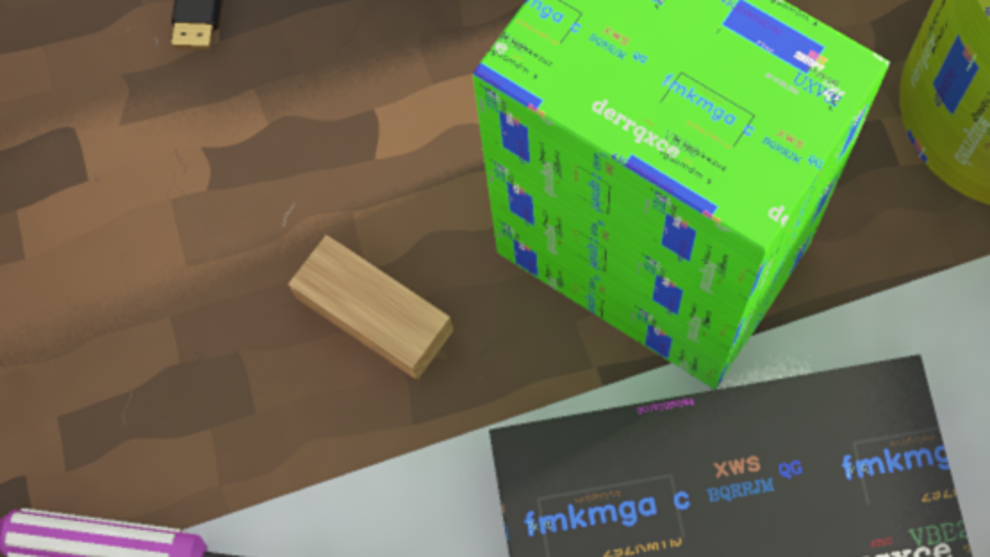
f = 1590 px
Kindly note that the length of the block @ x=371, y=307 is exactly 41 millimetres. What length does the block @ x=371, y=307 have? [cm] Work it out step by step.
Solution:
True size = 4.1 cm (given)
No estimate is needed, so the answer is 4.1 cm.
